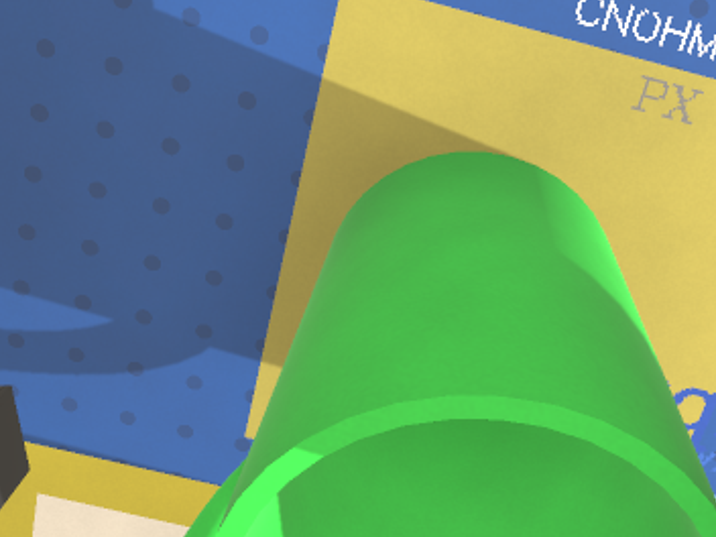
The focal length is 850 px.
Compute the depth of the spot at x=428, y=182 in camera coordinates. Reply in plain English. Relative to the camera, the spot at x=428, y=182 sits at a depth of 16.6cm.
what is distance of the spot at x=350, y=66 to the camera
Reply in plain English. The distance between the lens and the spot at x=350, y=66 is 17.7cm.
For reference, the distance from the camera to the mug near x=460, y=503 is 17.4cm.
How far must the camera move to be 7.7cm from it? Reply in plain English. It works out to 9.7cm.
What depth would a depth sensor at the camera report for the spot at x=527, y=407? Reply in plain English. The distance between the lens and the spot at x=527, y=407 is 9.3cm.
